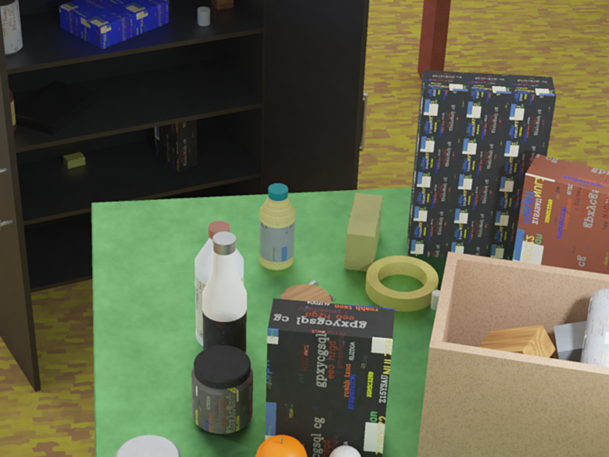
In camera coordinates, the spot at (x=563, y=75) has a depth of 4.37 meters.
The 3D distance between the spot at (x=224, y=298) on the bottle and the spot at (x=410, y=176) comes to 2.11 meters.
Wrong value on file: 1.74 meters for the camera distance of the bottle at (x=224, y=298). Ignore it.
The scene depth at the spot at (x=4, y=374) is 3.09 meters.
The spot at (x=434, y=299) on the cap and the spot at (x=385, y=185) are 1.81 meters apart.
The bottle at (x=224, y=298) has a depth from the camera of 1.78 meters.
